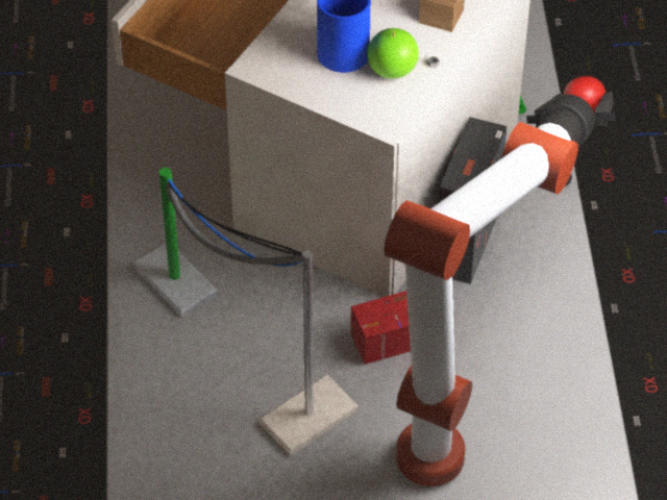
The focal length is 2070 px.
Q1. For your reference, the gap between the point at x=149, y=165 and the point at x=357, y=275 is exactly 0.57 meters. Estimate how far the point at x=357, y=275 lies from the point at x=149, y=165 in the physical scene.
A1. It comes to 0.57 meters.

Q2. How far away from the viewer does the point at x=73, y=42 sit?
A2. It's 6.09 meters away.

